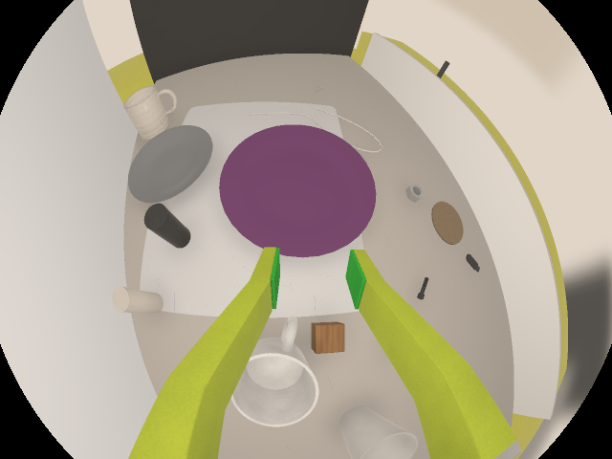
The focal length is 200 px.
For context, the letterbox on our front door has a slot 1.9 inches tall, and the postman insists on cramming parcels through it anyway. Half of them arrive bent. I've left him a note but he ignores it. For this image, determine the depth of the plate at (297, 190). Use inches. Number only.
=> 13.1
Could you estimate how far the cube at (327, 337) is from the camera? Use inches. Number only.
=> 9
